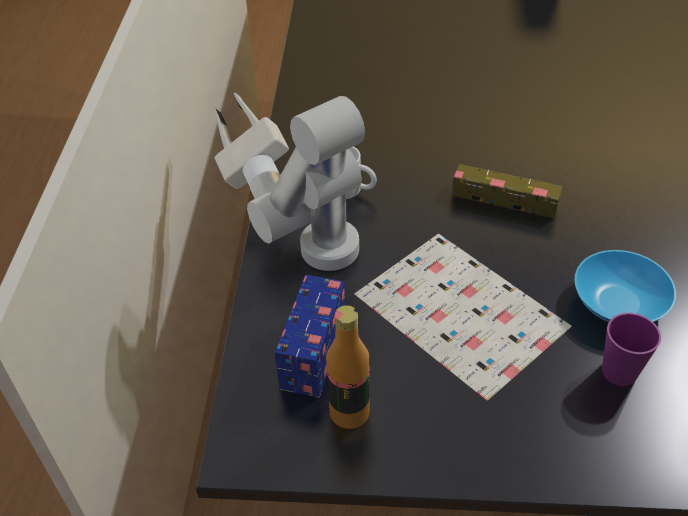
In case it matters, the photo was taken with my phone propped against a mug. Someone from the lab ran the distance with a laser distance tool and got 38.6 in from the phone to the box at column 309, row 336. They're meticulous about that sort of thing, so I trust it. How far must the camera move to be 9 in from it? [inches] 29.6 in
